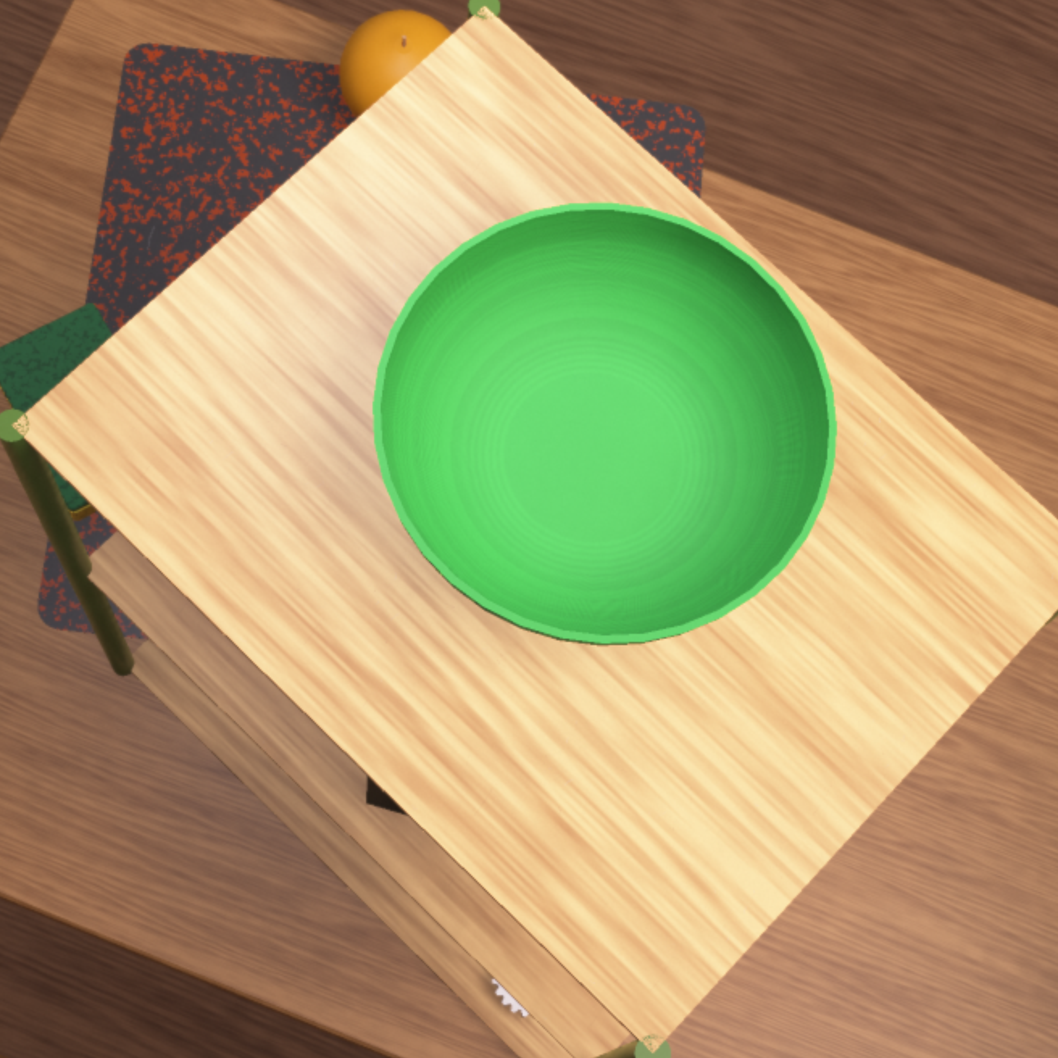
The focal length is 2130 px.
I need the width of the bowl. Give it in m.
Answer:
0.172 metres
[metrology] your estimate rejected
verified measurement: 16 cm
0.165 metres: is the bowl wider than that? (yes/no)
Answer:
No
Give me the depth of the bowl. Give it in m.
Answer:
0.784 metres
